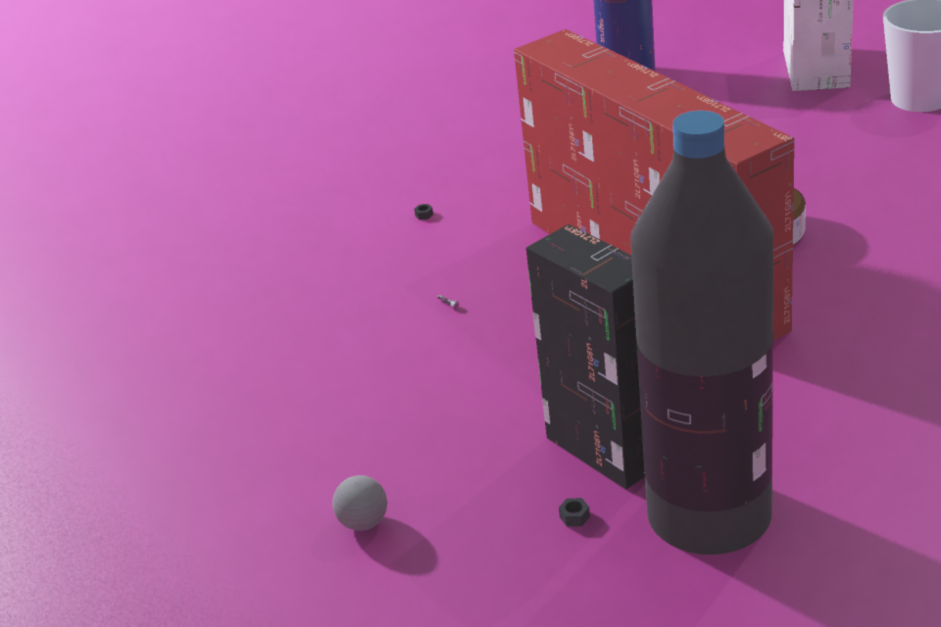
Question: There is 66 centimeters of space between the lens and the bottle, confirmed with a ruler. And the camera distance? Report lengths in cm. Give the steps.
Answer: Distance ~ 66.0 cm, as given
So the depth is 66.0 cm.
